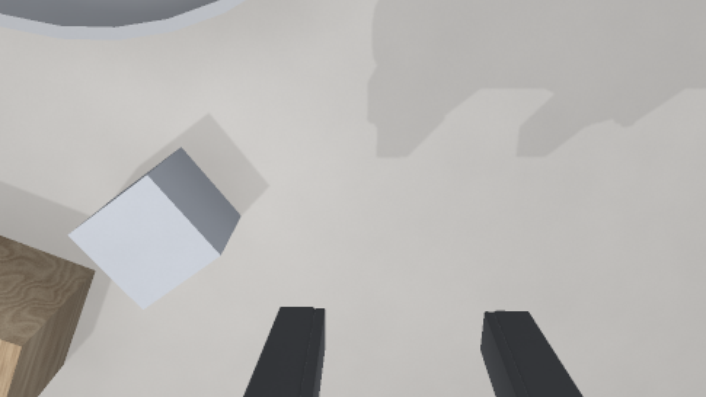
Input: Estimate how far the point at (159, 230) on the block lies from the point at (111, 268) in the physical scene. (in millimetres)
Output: Roughly 21 millimetres.
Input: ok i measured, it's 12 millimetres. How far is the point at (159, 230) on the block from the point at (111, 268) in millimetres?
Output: 12 millimetres.
